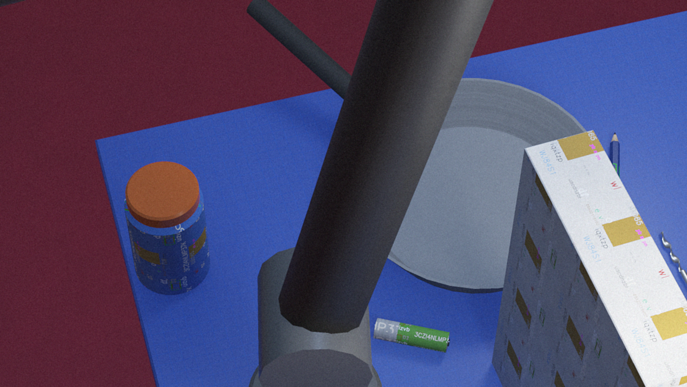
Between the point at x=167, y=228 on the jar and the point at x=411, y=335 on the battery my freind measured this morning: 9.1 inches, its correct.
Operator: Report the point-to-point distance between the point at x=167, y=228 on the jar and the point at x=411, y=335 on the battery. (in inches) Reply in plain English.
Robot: The answer is 9.1 inches.
